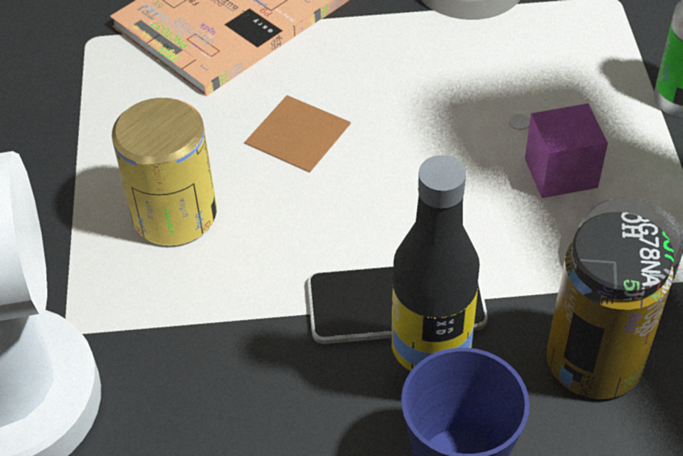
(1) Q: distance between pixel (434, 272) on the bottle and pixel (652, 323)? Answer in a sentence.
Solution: Measured point to point, pixel (434, 272) on the bottle and pixel (652, 323) are 17cm apart.
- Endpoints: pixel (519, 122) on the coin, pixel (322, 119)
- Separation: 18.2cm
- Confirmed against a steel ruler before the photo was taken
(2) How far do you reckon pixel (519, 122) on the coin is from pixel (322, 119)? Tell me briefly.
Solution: Straight-line distance, pixel (519, 122) on the coin to pixel (322, 119): 18.2cm.
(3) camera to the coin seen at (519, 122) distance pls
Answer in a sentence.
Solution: The scene depth at the coin seen at (519, 122) is 109cm.
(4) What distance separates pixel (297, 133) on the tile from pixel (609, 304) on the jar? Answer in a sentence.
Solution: The Euclidean distance from pixel (297, 133) on the tile to pixel (609, 304) on the jar measures 38.3cm.
